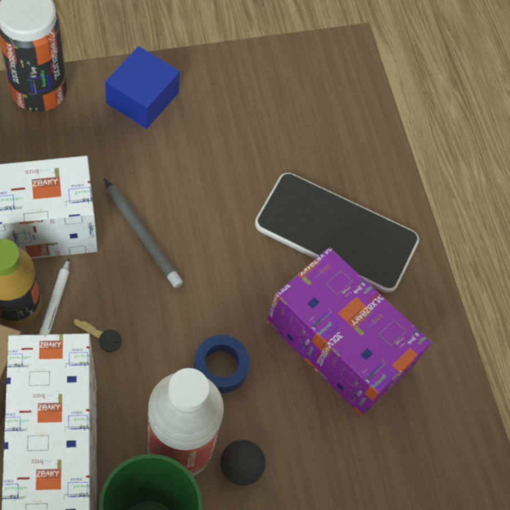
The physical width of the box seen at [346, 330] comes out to 5.1 inches.
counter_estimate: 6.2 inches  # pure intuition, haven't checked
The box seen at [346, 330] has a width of 5.1 inches.
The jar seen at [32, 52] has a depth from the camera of 36.6 inches.
